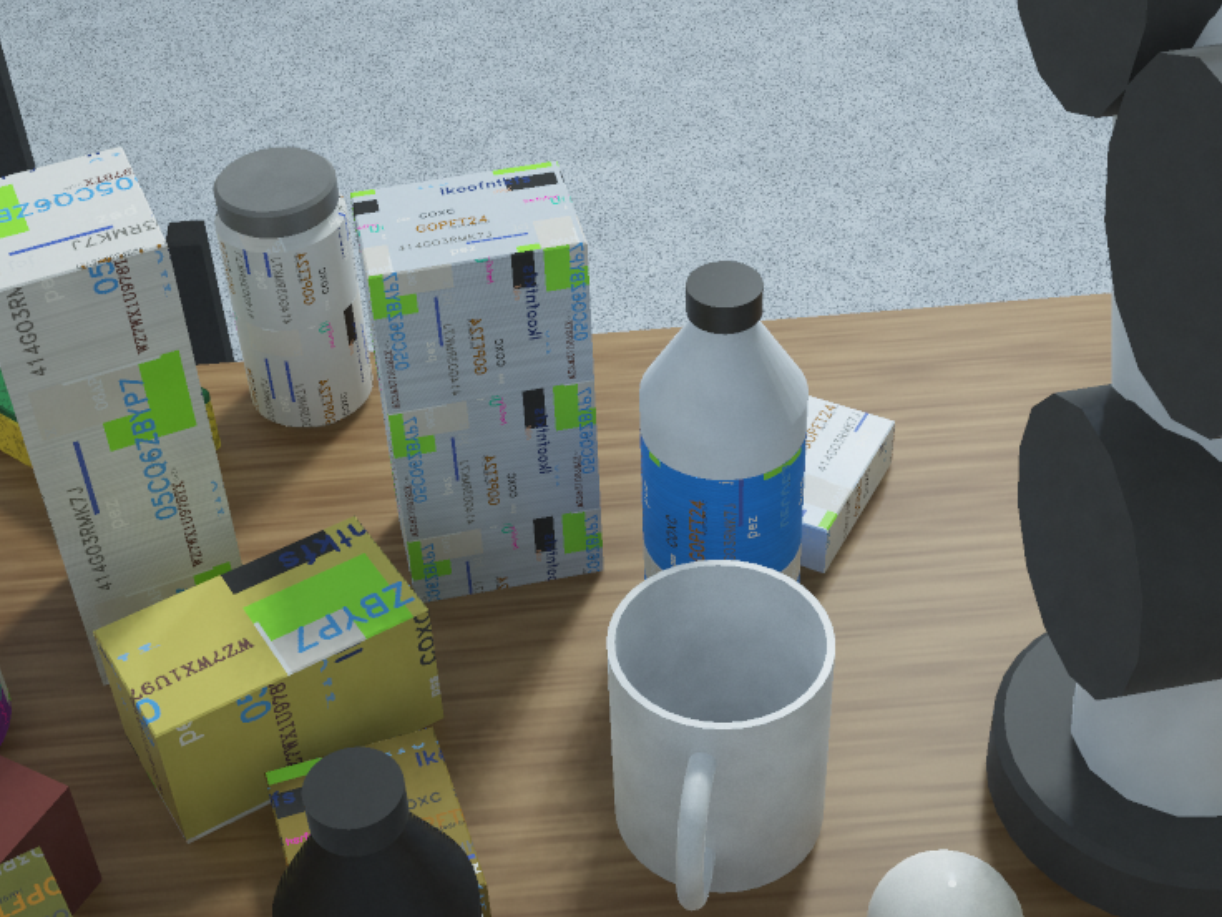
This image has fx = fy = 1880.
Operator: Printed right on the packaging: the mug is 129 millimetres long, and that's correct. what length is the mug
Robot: It's 129 millimetres long.
